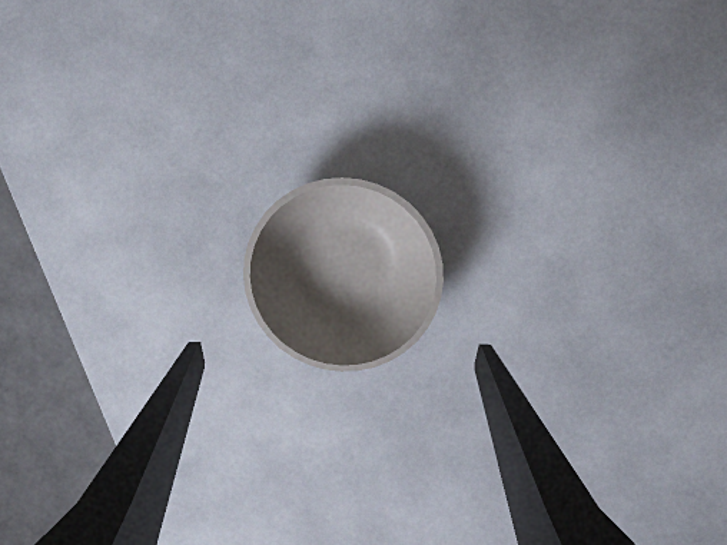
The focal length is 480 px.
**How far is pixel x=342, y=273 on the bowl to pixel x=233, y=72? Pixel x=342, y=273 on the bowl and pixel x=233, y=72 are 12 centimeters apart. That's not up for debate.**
12 centimeters.

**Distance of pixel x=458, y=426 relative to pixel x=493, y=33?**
21.5 centimeters.

